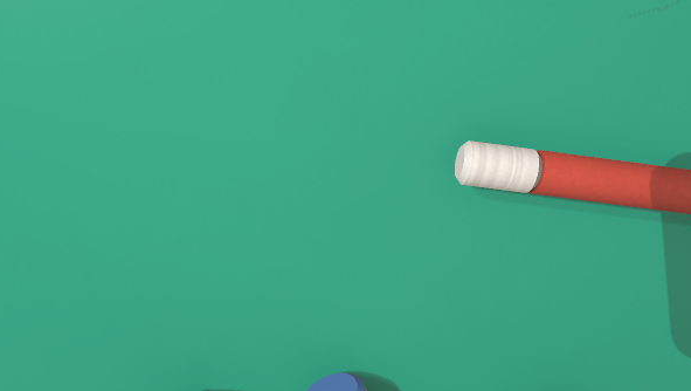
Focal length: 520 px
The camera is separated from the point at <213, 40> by 3.4 inches.
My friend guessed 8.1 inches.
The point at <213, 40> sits 3.4 inches from the camera.
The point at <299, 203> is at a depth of 3.8 inches.
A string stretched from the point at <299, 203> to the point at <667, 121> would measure 2.6 inches.
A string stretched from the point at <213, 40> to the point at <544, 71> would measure 2.2 inches.
